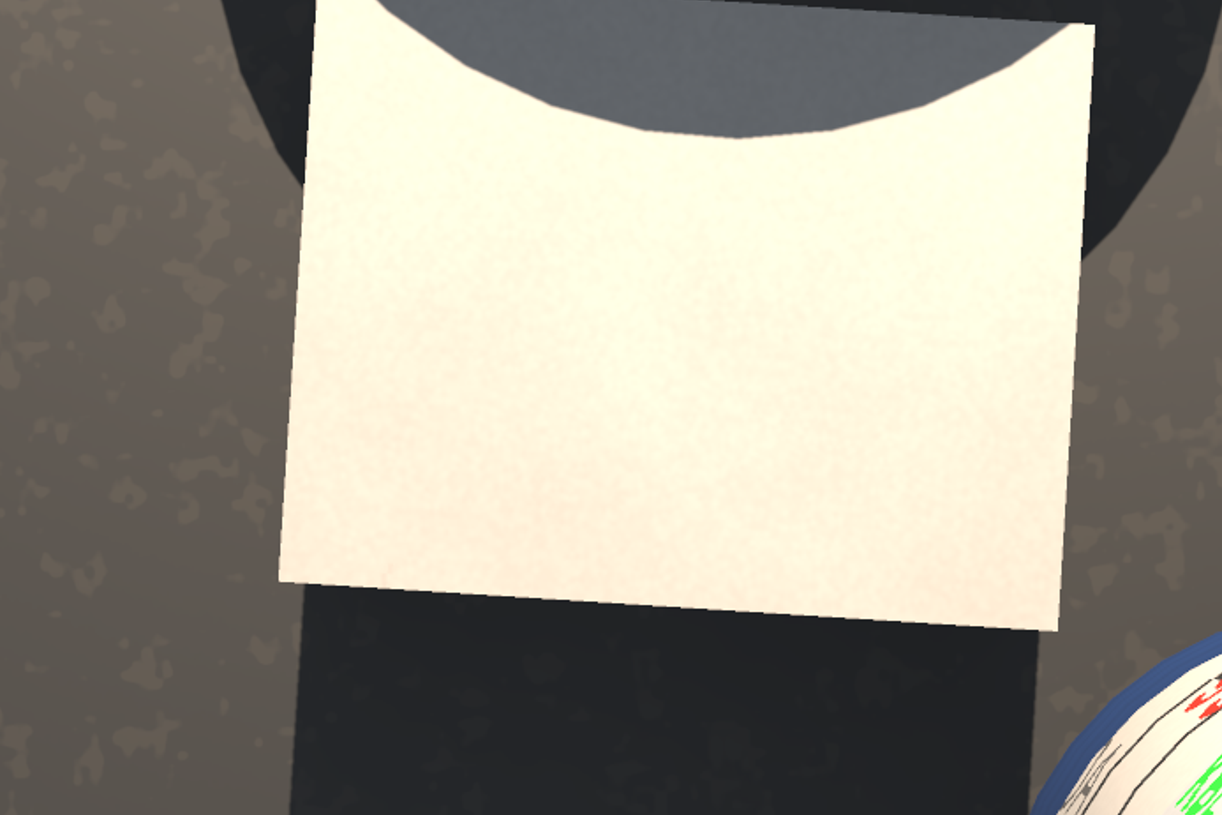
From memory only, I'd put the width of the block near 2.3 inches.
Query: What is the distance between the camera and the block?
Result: 9 inches
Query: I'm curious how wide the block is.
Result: 2.4 inches
